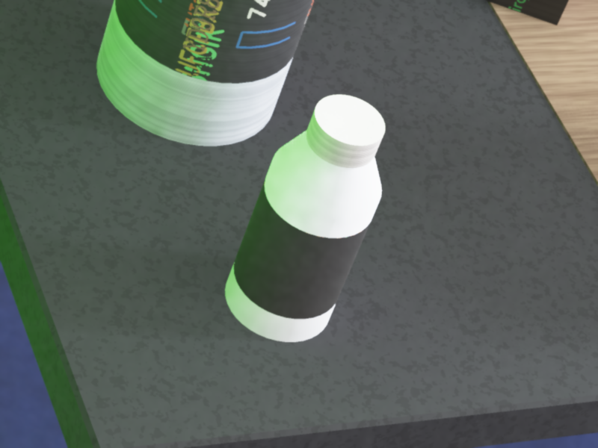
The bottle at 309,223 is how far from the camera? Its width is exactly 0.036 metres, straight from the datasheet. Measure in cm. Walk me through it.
Actual size = 3.6 cm, as given
Edge pixels: (259, 196), (362, 238)
Size in pixels = √((362 − 259)² + (238 − 196)²) = 111 px
Focal length ≈ 2300 px
Depth = focal length × actual size / size in pixels = 2300 × 3.6 / 111 = 74.6 cm
